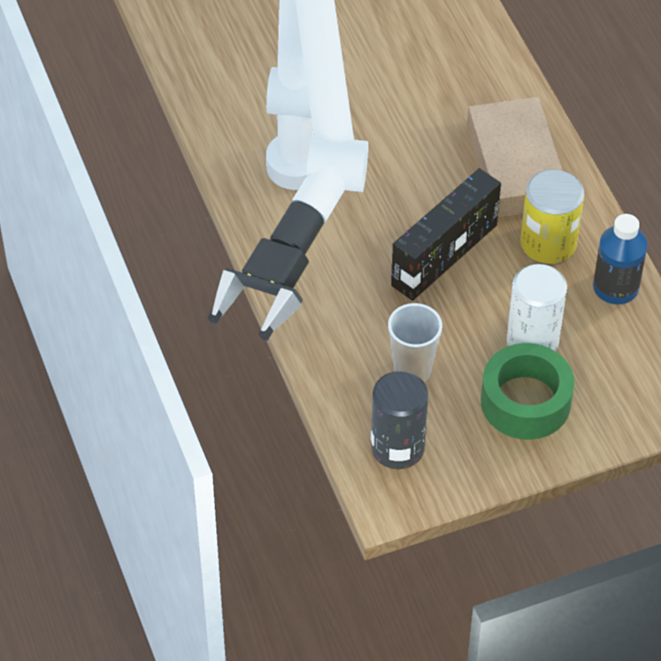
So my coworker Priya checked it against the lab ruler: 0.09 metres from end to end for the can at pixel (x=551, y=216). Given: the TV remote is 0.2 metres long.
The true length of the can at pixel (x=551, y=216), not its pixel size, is 0.09 metres.
